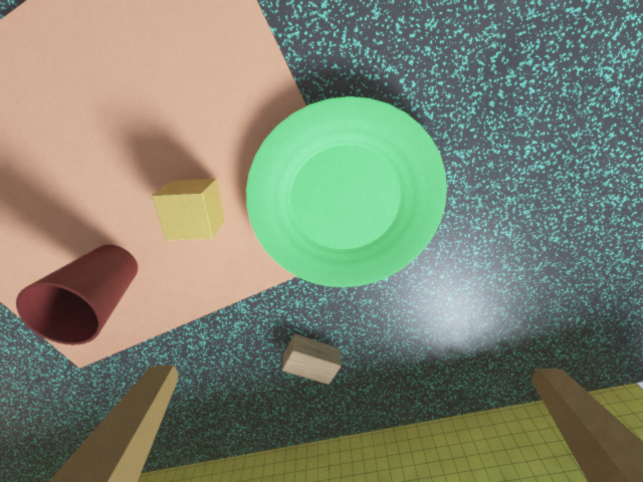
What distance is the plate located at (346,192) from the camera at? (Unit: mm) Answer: 343 mm
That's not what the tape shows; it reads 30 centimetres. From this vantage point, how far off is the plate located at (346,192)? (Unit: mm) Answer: 300 mm
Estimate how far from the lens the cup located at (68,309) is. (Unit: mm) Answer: 298 mm
